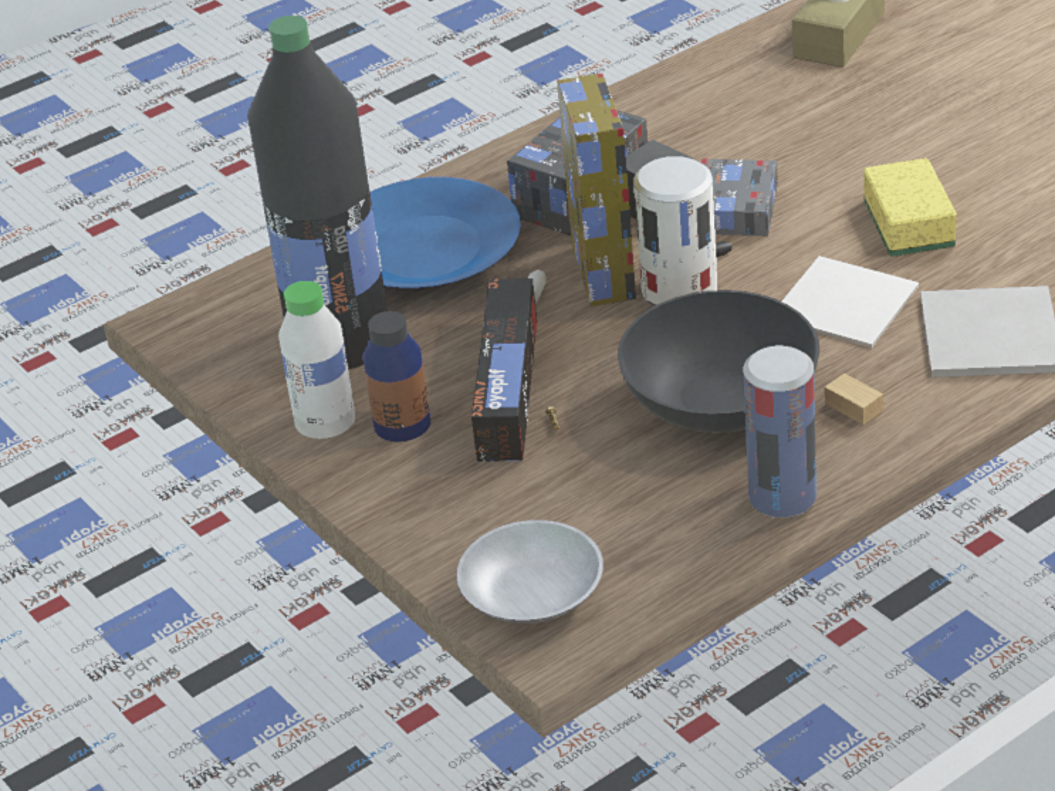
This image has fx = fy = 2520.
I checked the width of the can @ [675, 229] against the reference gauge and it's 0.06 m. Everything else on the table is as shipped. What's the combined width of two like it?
0.12 m.
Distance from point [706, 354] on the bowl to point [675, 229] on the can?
0.1 m.
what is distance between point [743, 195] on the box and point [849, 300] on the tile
0.15 m.
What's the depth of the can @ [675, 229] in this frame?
1.99 m.
